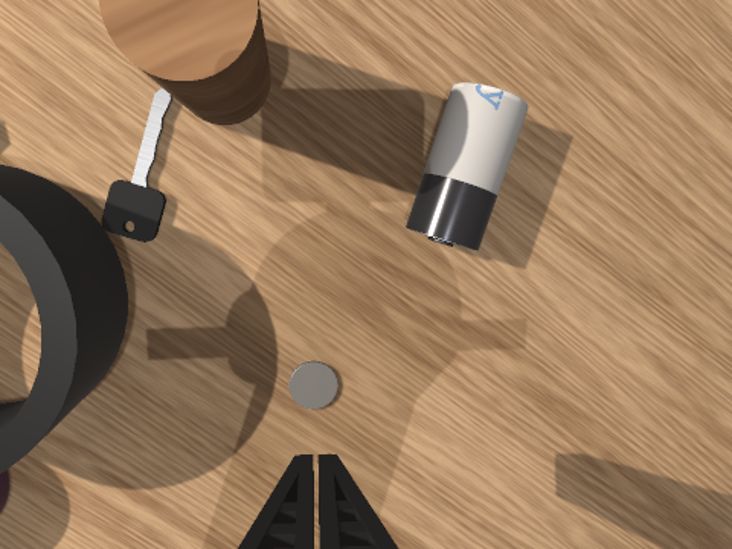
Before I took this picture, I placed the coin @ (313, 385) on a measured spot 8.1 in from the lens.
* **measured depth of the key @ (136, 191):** 7.3 in
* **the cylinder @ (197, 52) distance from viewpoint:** 4.6 in
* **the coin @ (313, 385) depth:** 8.1 in
